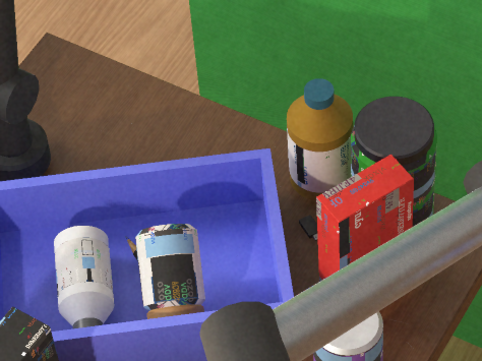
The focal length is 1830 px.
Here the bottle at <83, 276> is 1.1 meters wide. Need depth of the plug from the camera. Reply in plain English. That's 1.9 meters.
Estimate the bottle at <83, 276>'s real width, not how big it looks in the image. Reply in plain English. Roughly 0.05 meters. The 1.1 meters figure must have the wrong number or unit.
